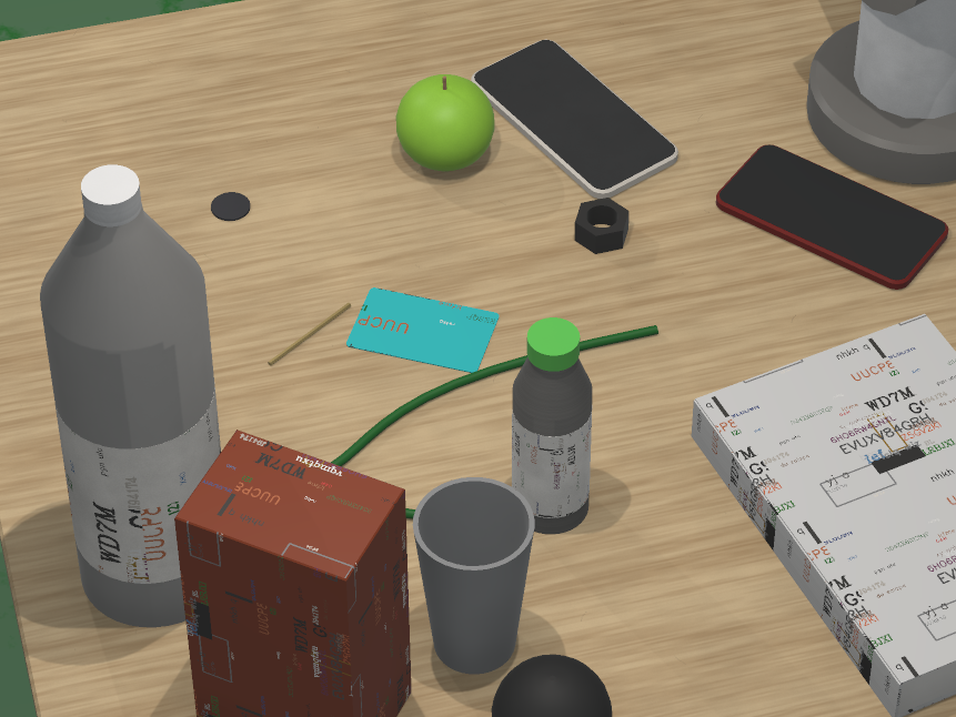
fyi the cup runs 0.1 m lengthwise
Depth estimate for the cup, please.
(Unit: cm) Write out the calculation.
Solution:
Physical size ≈ 10.0 cm (from the question)
Endpoints: (465, 477), (499, 667)
Apparent size = √((499 - 465)² + (667 - 477)²) = 193 px
Focal length ≈ 3140 px
Distance from the camera = focal length × physical size / apparent size = 3140 × 10.0 / 193 = 162.7 cm
